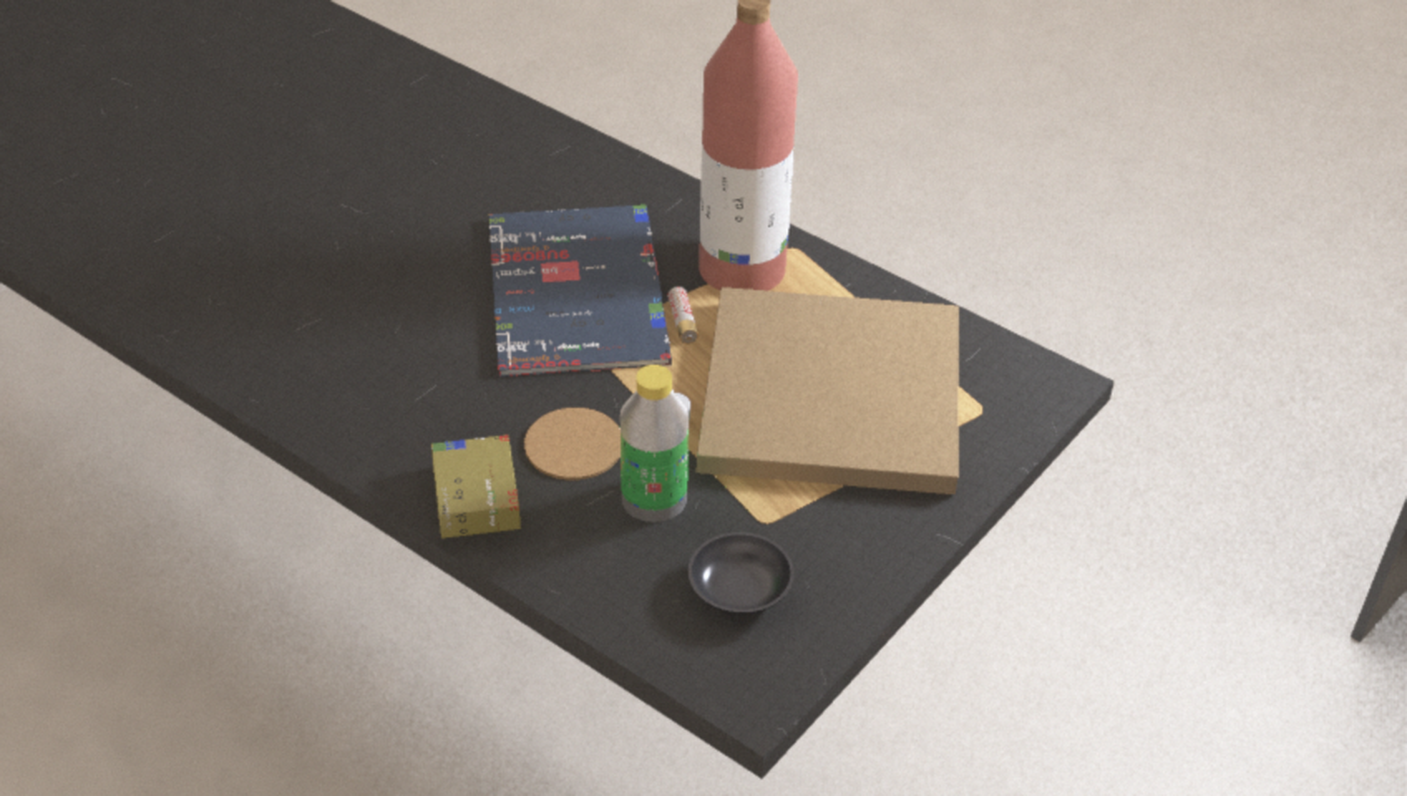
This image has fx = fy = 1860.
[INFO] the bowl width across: 9 centimetres
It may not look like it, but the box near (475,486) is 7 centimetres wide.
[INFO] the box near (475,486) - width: 7 centimetres
